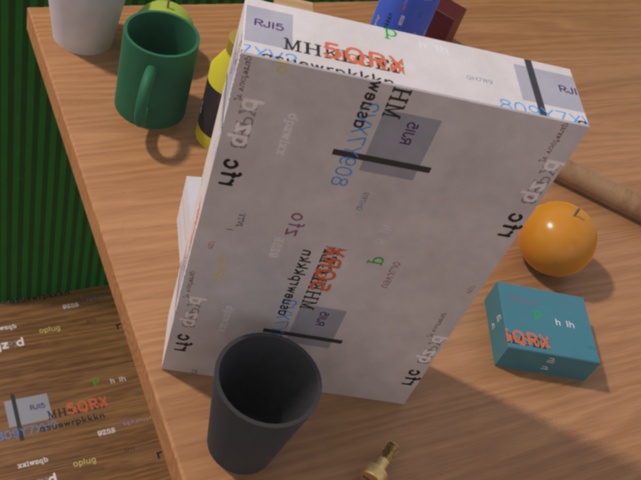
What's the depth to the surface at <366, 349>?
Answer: Roughly 0.632 m.
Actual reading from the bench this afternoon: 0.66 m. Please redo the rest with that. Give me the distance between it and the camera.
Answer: Based on your figure, 0.66 m.
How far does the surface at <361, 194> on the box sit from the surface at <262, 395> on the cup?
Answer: Straight line: 0.2 m.
